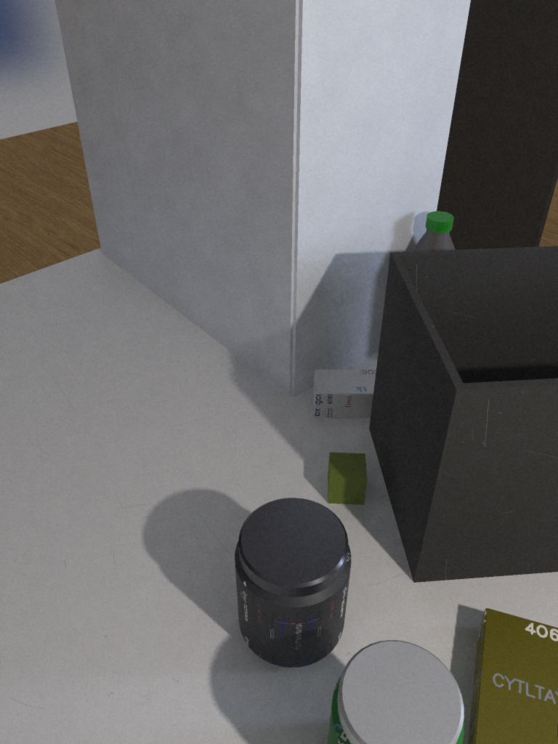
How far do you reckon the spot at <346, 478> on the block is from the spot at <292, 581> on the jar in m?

Around 0.187m, point to point.

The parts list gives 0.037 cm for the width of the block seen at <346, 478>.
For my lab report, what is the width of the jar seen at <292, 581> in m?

The jar seen at <292, 581>: about 0.082m.

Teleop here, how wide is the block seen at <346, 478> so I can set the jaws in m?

0.037 cm can't be right. It looks like about 0.037m.

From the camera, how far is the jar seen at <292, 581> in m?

About 0.439m.

